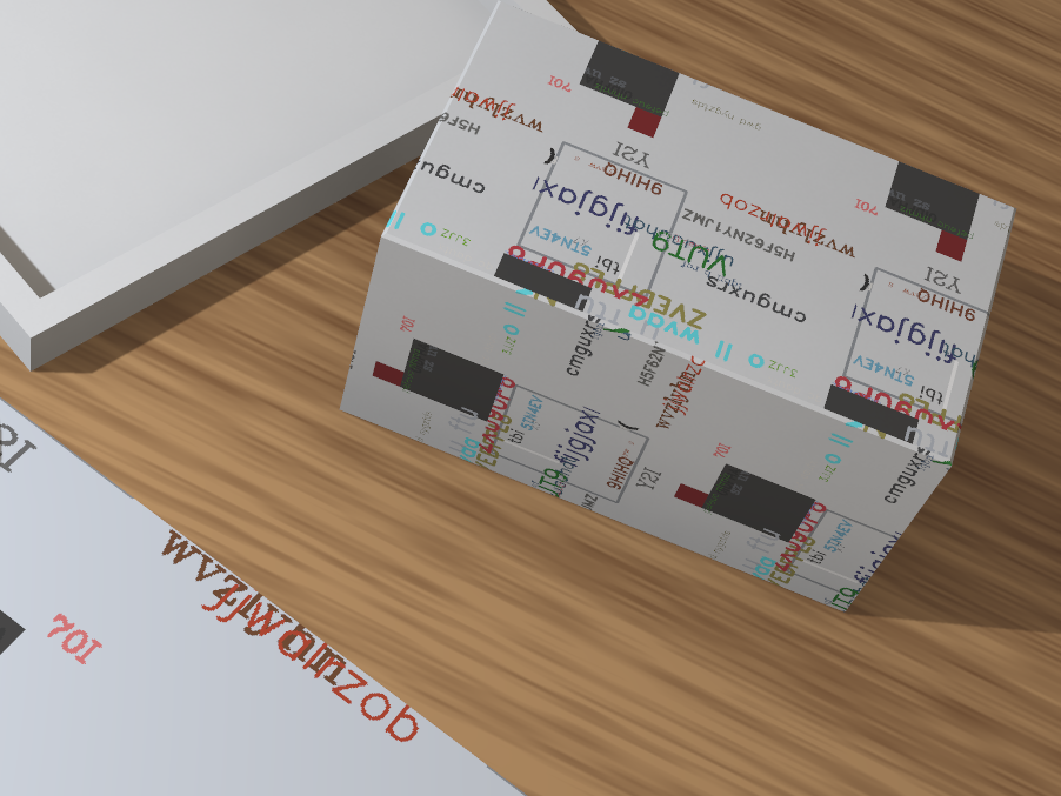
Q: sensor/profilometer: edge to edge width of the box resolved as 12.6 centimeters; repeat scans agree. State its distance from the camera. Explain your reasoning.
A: Actual span = 12.6 cm (from the question)
Edge pixels: (400, 197), (961, 423)
Apparent span = √((961 - 400)² + (423 - 197)²) = 605 px
Focal length ≈ 2070 px
Depth = focal length × actual span / apparent span = 2070 × 12.6 / 605 = 43.1 cm
